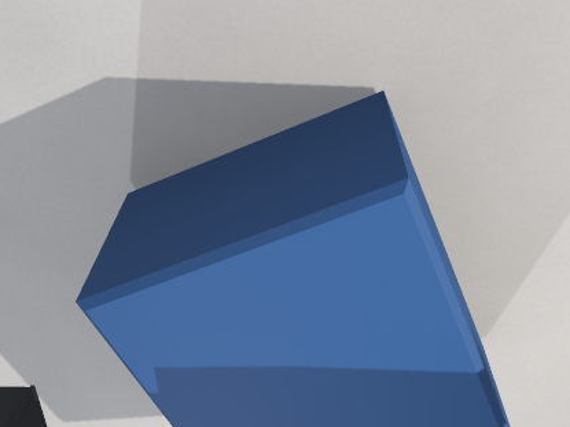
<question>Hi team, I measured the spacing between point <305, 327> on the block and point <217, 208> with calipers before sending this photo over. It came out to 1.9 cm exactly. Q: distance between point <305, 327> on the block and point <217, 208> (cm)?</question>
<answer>1.9</answer>
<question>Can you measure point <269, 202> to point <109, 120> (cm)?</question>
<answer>3.3</answer>
